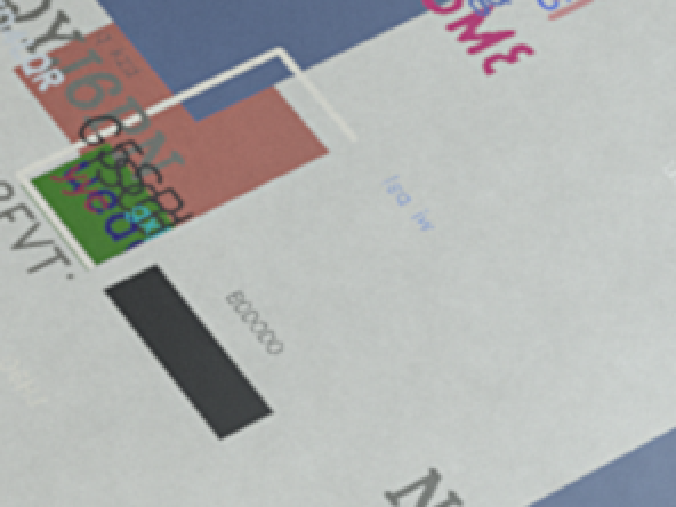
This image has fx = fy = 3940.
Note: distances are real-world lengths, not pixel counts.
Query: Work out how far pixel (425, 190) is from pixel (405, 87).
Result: My estimate is 13 millimeters.
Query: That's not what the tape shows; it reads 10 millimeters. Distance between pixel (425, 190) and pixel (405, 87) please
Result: 10 millimeters
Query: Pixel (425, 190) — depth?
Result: That's 289 millimeters.
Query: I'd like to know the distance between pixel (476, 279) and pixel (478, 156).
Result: Straight line: 12 millimeters.
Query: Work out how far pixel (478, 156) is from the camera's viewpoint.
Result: 291 millimeters from the camera.
